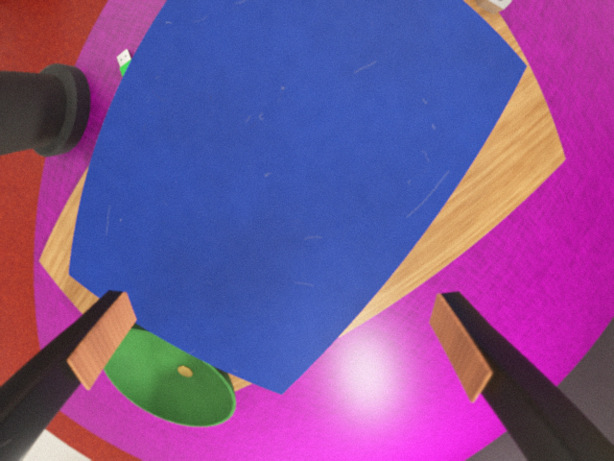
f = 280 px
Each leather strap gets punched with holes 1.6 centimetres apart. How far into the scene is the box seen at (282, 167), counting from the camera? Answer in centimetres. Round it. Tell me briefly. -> 12 centimetres or so.
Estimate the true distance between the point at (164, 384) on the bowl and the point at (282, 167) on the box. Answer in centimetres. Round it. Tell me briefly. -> Close to 32 centimetres.
